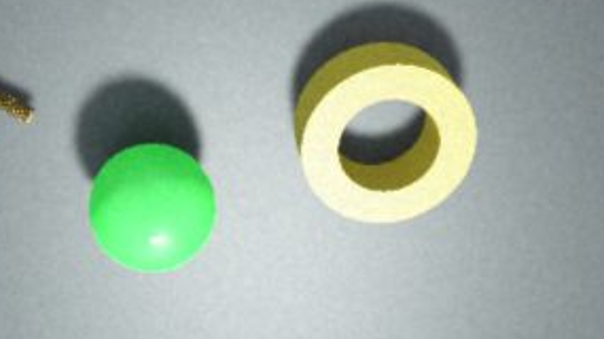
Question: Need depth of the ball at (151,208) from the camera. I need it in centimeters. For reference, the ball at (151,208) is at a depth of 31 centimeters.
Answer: 31

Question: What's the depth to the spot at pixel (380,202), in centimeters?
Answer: 34.1

